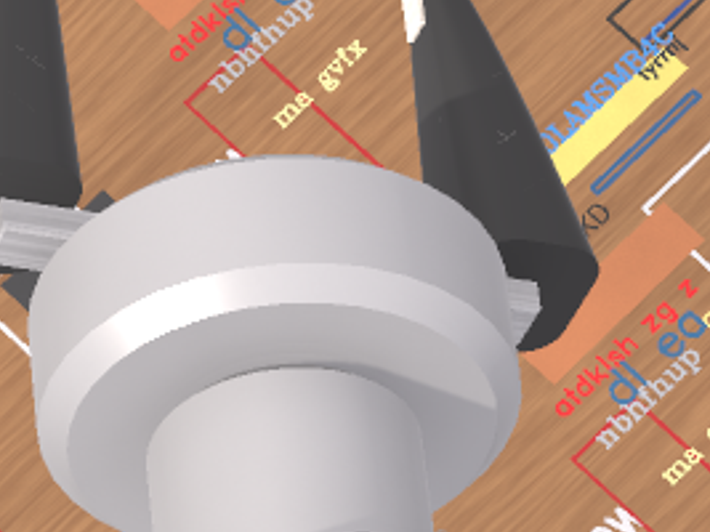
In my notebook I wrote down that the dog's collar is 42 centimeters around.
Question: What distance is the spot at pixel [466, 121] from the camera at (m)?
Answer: 1.072 metres

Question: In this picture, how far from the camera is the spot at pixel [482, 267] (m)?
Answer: 1.027 metres

